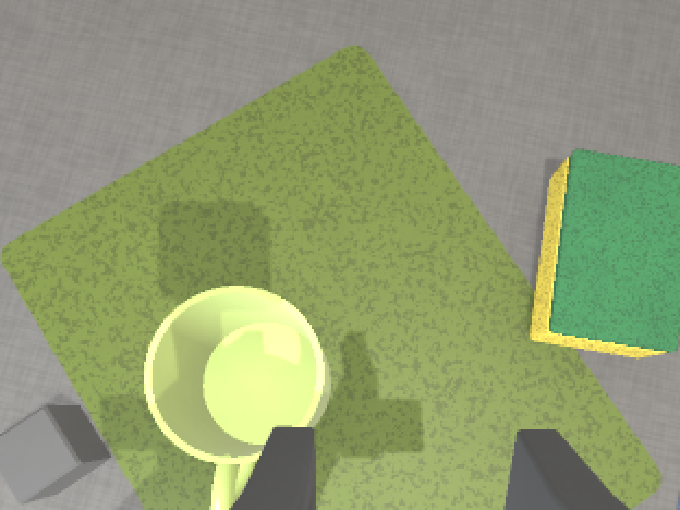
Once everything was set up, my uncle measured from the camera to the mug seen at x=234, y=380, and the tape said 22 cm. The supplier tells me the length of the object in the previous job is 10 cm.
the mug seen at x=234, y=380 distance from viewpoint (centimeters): 22
